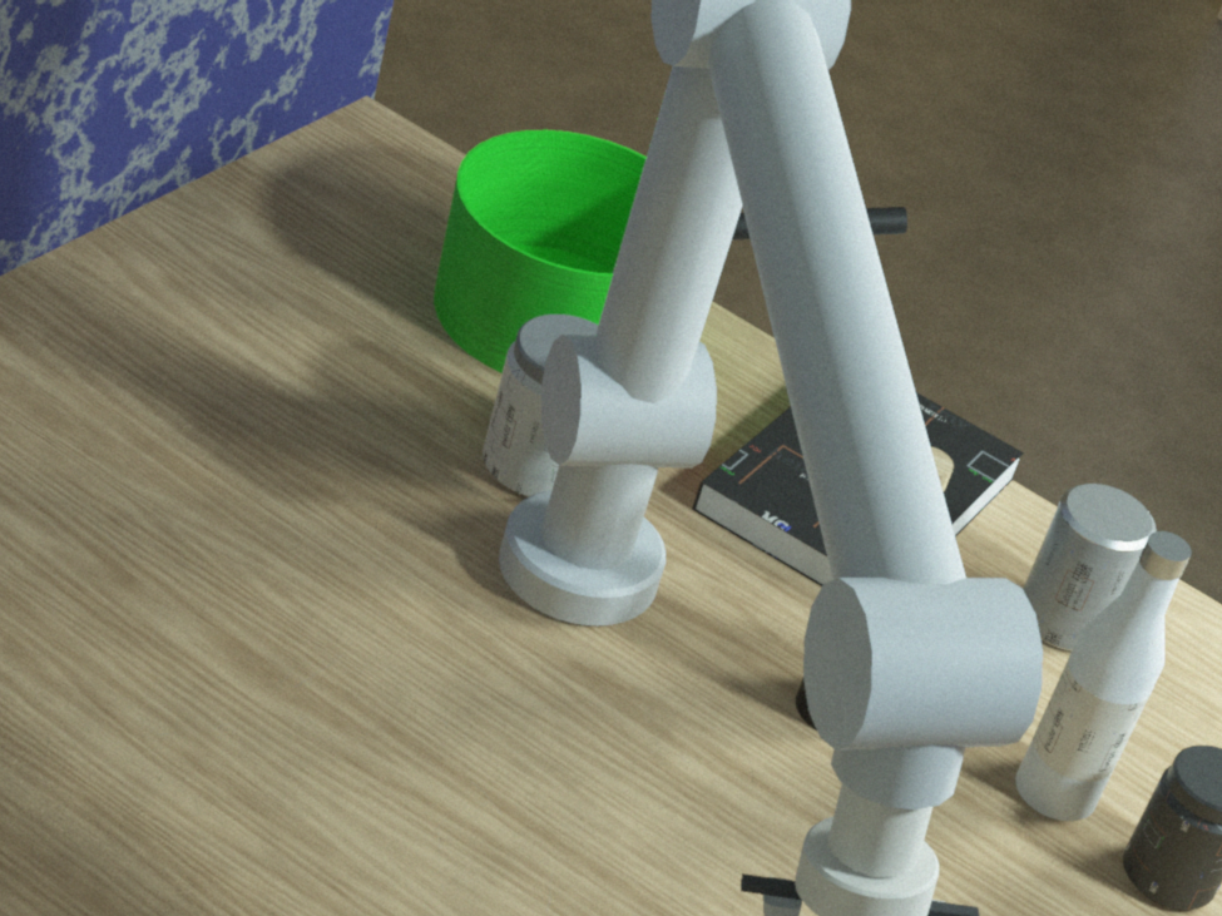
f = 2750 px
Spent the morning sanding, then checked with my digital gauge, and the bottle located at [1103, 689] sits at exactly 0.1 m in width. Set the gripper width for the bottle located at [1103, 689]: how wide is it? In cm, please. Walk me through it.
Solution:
True size = 10.0 cm (as stated)
Answer: 10.0 cm
